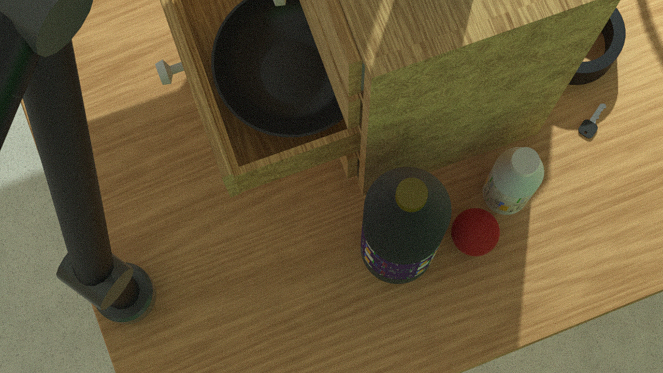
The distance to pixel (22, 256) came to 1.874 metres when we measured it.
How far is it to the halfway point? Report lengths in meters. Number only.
0.937
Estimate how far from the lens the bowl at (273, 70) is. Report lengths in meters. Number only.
1.175
